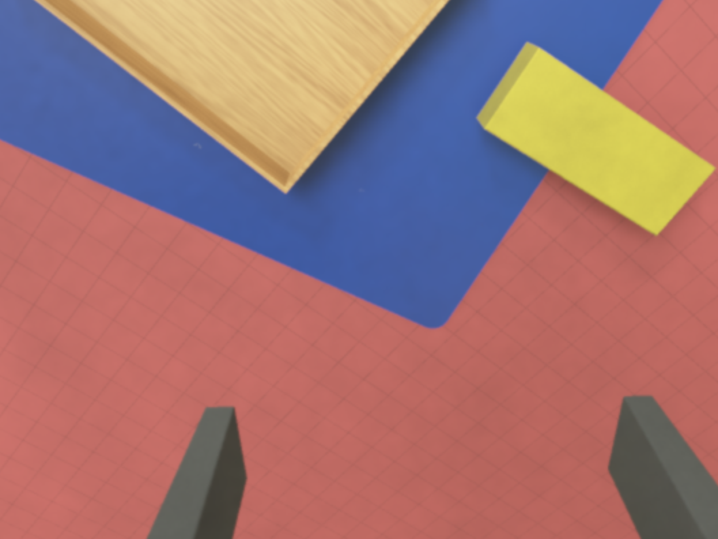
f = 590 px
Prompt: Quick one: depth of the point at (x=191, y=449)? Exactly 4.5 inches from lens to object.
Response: It's 4.5 inches, as stated.

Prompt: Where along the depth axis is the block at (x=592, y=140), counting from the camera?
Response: That's 15.4 inches.

